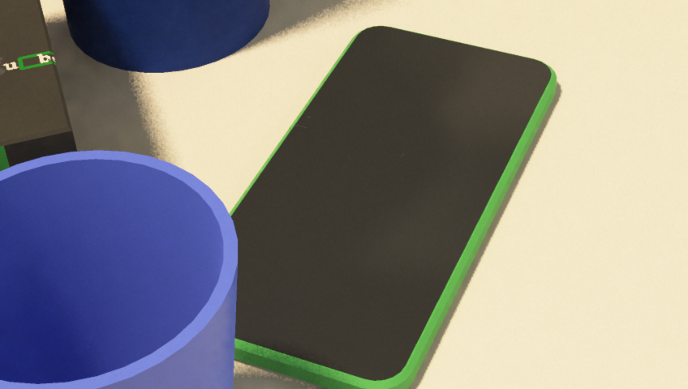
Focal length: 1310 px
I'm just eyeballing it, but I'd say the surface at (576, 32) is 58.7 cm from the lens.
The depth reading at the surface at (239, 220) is 39.9 cm.
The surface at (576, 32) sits 47.7 cm from the camera.
